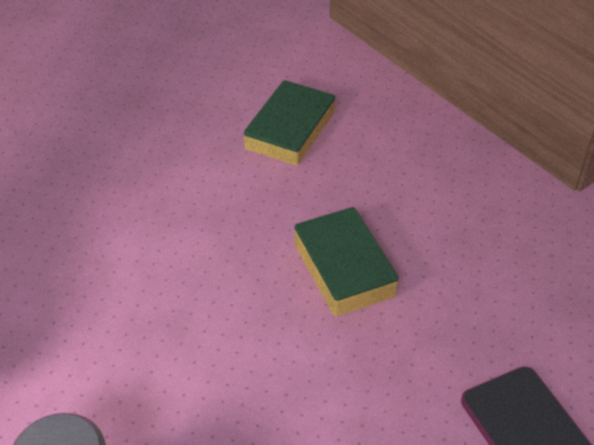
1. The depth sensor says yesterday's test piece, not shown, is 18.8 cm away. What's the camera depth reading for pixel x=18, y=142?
About 103.6 cm
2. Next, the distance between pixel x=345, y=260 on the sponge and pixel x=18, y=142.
About 40.7 cm
